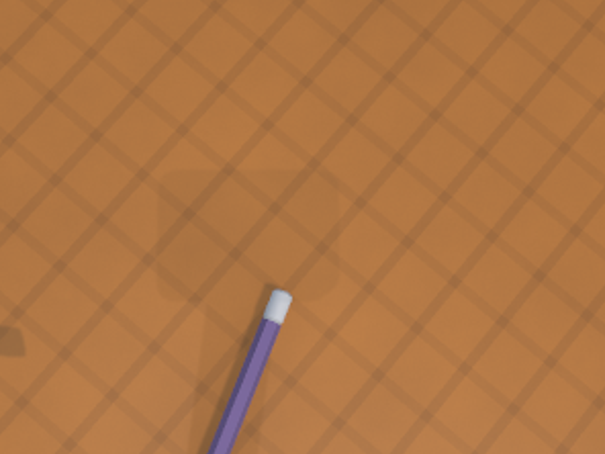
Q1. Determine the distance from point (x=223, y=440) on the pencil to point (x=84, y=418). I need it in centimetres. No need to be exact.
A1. approximately 5 cm

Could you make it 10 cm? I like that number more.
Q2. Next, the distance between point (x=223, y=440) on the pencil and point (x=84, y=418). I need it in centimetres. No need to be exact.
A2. approximately 5 cm

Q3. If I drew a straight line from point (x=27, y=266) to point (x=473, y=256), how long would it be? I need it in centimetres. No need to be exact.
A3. approximately 16 cm

